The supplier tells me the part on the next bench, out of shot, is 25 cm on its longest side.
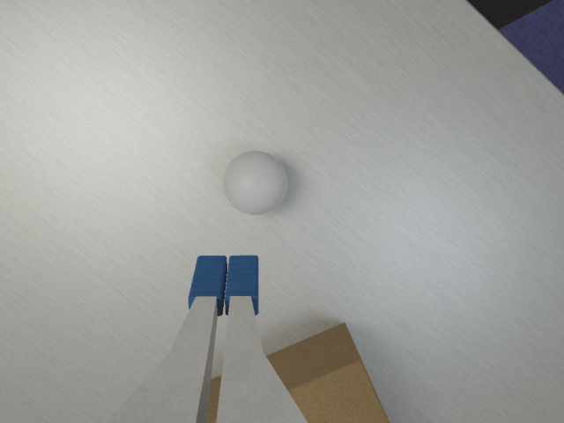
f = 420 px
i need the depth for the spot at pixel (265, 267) about 29.2 cm
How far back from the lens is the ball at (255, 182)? about 24.4 cm
